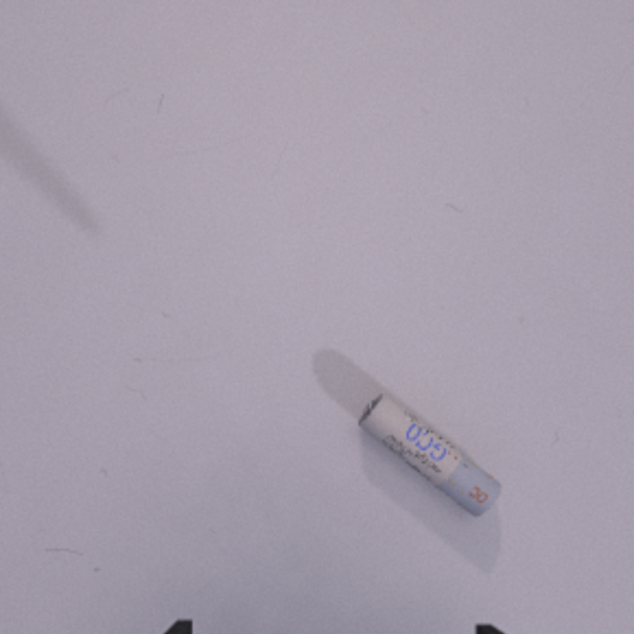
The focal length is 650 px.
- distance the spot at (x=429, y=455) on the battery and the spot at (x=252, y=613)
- 0.083 metres
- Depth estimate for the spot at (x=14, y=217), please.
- 0.226 metres
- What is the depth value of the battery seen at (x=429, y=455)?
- 0.211 metres
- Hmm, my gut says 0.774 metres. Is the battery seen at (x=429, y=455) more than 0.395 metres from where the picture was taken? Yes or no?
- No
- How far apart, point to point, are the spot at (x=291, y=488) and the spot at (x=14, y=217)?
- 0.136 metres
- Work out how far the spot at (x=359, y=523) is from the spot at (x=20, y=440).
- 0.122 metres
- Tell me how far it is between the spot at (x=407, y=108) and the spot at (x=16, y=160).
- 0.138 metres
